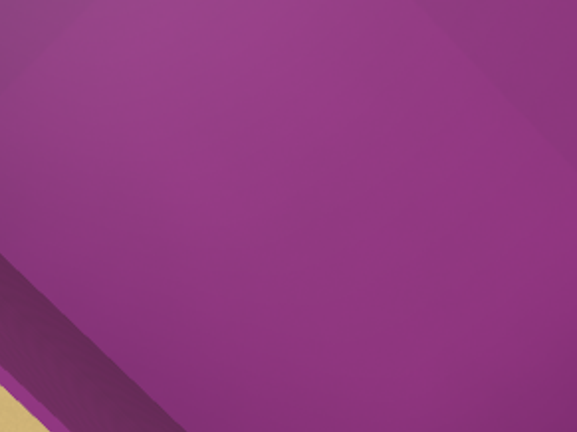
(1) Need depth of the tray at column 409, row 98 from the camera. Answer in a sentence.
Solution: Its depth is about 239 mm.
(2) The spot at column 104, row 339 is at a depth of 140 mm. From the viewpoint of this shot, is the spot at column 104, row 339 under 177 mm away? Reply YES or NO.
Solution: YES
